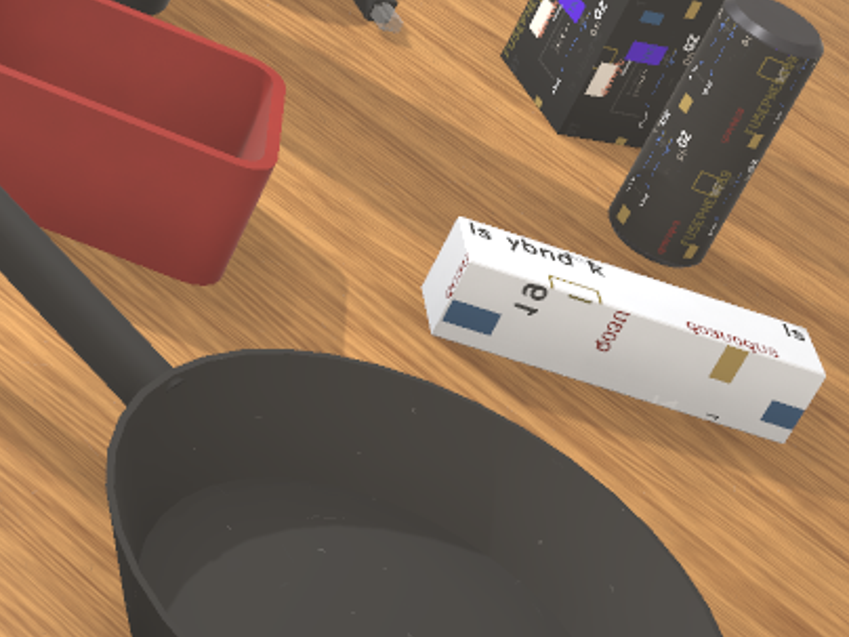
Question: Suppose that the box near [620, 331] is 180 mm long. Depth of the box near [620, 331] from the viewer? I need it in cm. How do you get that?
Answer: Physical span = 18.0 cm (as stated)
Endpoints: (432, 271), (814, 394)
Span in the image = sqrt((814 - 432)^2 + (394 - 271)^2) = 401 px
Focal length ≈ 2550 px
Distance from the camera = focal length * physical span / span in the image = 2550 * 18.0 / 401 = 114.5 cm
